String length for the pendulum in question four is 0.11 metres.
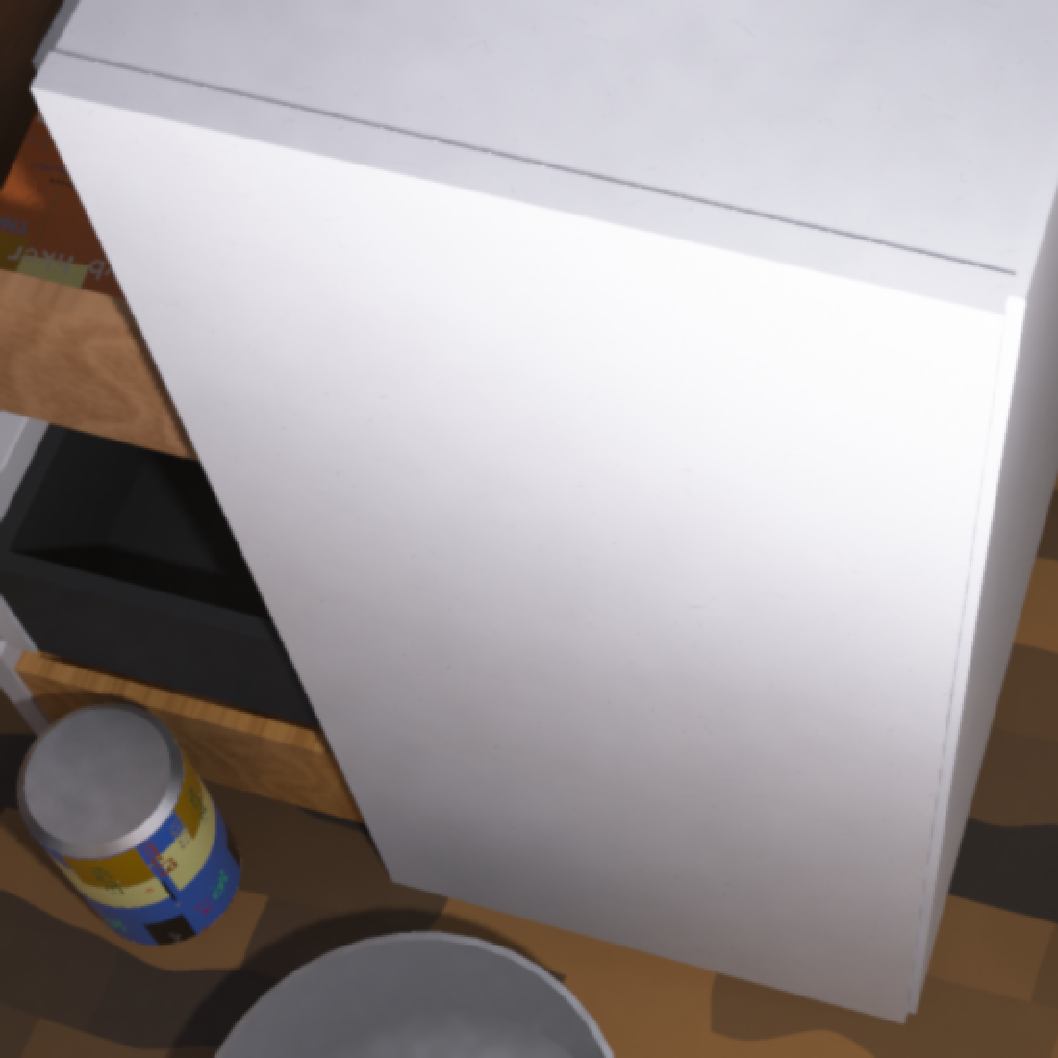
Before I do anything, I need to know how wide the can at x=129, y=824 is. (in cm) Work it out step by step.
Distance from the camera ≈ 96.8 cm
Edges: (63, 870), (199, 779)
Apparent span = √((199 - 63)² + (870 - 779)²) = 164 px
Focal length ≈ 2410 px
True span = distance from the camera · apparent span / focal length = 96.8 · 164 / 2410 = 6.6 cm
